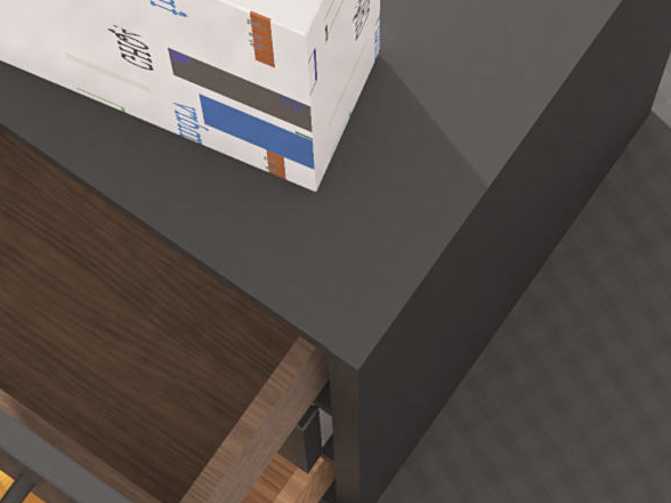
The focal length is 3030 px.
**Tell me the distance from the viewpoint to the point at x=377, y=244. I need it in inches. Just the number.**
45.8

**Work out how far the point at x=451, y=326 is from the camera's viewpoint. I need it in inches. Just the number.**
53.4

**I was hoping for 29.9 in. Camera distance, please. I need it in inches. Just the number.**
53.4

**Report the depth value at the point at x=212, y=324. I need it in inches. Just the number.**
50.7

